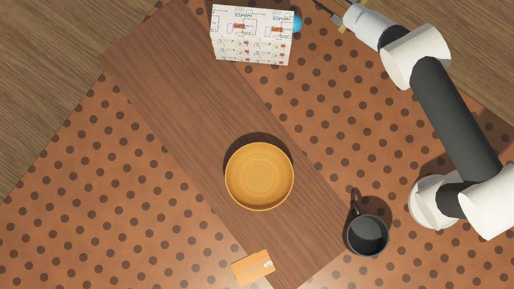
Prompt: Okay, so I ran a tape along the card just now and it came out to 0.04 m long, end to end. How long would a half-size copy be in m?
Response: 0.02 m.

